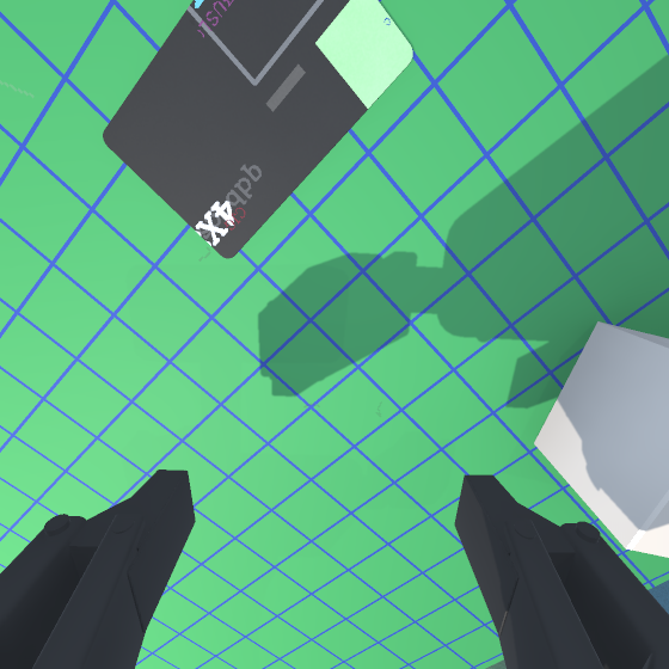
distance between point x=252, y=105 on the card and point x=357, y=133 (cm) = 3.3
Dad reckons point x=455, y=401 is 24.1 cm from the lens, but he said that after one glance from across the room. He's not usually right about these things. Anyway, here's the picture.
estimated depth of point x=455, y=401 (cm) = 13.2
